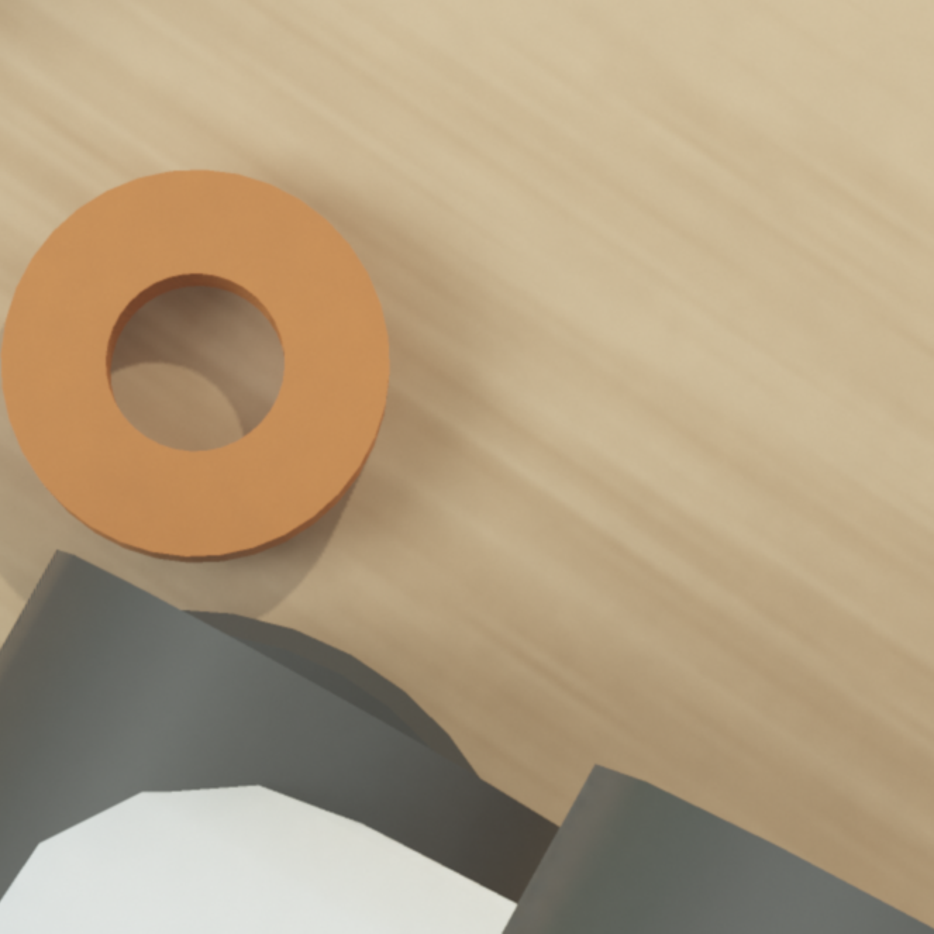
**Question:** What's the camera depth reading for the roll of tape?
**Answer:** The distance from the camera to the roll of tape is 86.1 cm.

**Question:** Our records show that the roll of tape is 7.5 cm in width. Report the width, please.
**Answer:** The true width of the roll of tape is 7.5 cm.

